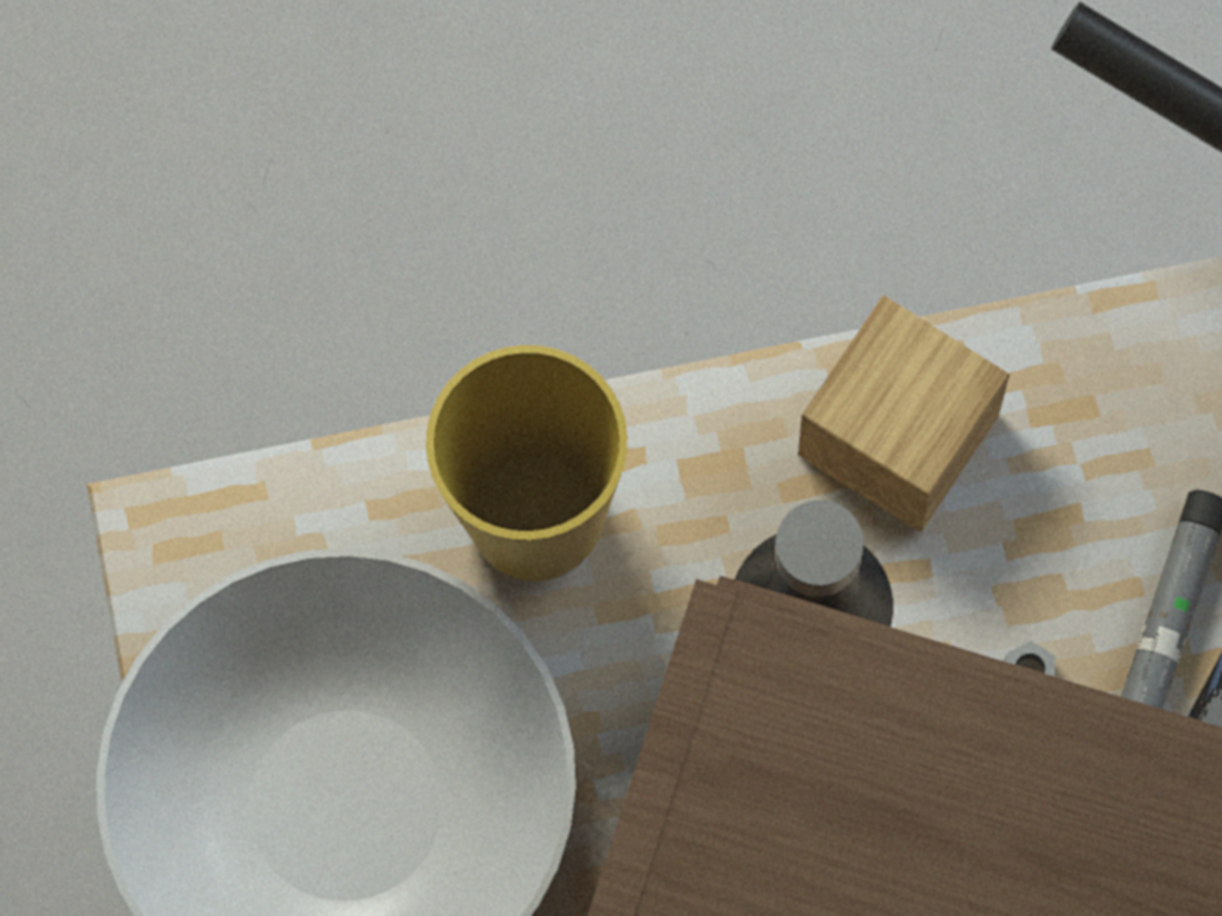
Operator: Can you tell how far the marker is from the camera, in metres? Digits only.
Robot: 1.7
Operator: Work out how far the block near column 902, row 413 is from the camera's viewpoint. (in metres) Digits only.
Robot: 1.67
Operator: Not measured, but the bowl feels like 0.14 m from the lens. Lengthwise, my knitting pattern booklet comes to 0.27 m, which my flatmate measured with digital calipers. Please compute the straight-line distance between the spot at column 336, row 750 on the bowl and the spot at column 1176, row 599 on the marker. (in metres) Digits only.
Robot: 0.34
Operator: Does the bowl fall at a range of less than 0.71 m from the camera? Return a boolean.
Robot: false
